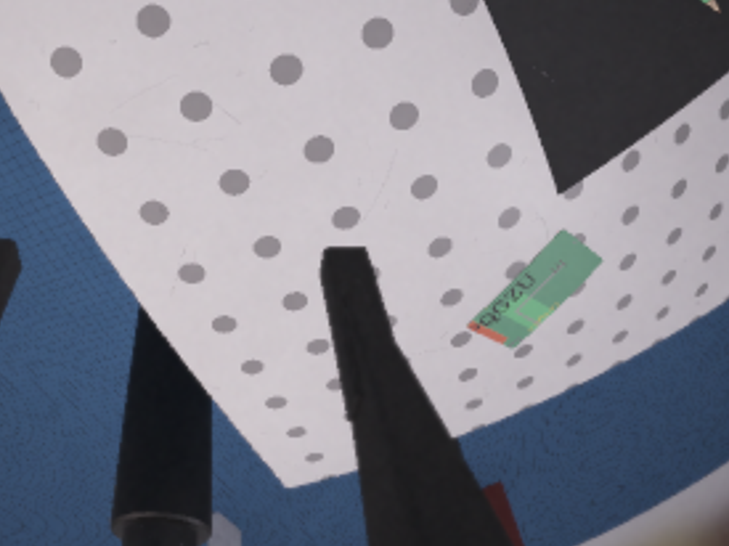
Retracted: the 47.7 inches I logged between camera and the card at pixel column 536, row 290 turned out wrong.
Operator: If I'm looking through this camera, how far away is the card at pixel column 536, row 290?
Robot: I'd estimate 13.8 inches.
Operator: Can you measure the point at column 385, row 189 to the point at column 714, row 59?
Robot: 8.5 inches
